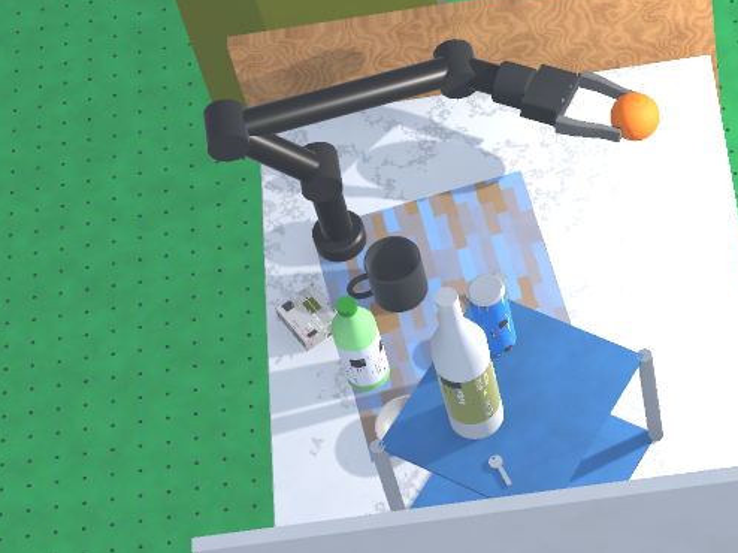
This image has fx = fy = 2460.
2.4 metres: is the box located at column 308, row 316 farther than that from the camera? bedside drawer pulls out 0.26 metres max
Yes
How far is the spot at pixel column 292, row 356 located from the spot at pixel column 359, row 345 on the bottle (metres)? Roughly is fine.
0.2 metres
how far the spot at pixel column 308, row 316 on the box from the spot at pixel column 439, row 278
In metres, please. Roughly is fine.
0.2 metres
